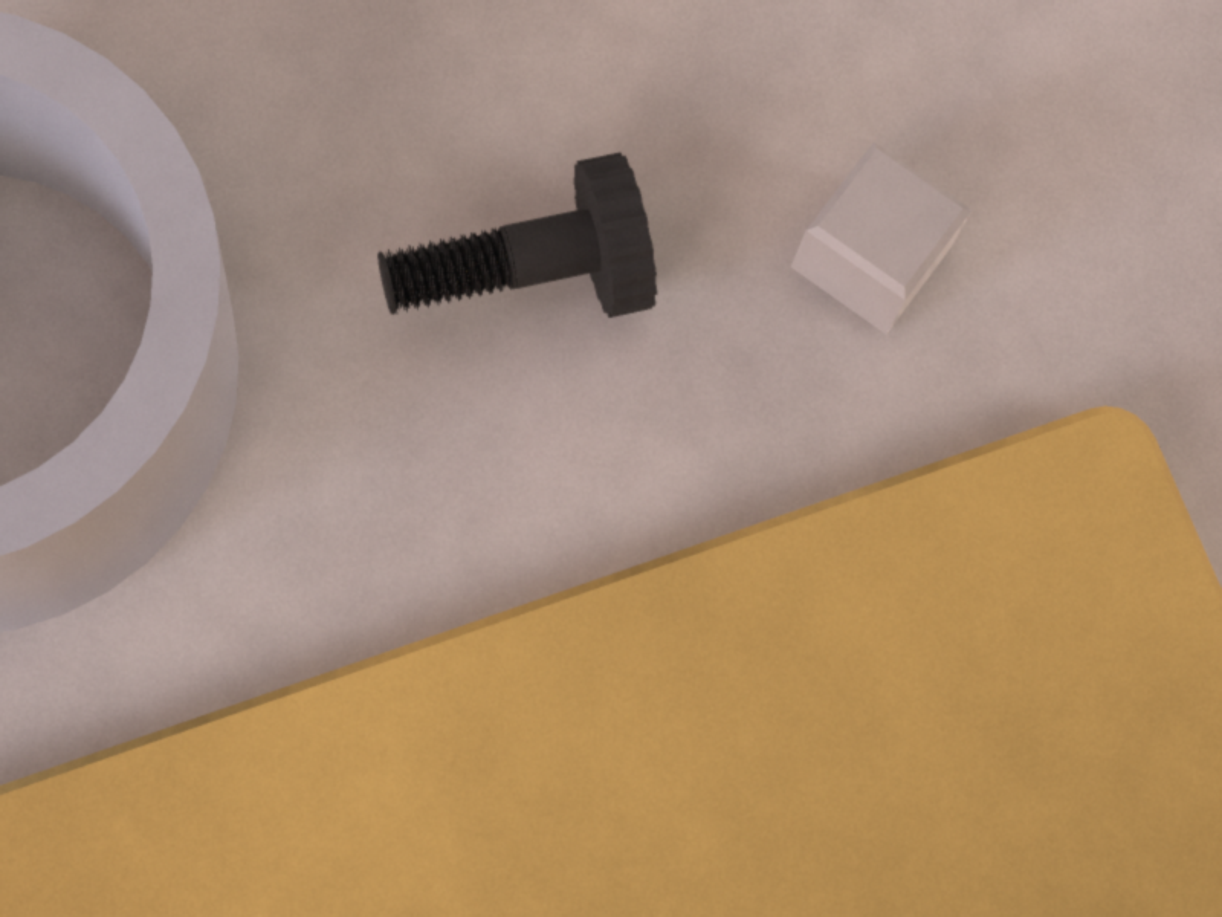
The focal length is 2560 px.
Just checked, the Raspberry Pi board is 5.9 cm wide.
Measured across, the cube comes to 2.2 cm.
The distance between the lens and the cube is 45.7 cm.
